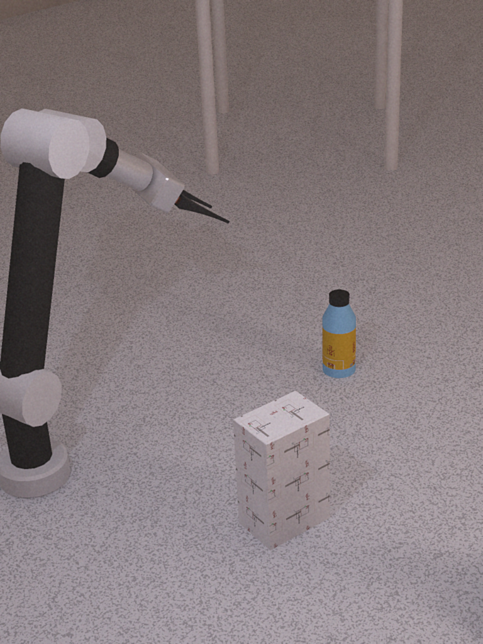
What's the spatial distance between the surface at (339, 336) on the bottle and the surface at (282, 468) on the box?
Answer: 37 cm
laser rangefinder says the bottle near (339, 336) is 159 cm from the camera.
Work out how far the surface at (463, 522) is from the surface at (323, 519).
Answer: I get 17 cm.
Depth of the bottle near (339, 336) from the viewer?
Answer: 159 cm.
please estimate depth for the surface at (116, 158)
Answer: The depth is 148 cm.
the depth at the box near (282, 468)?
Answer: 127 cm from the camera.
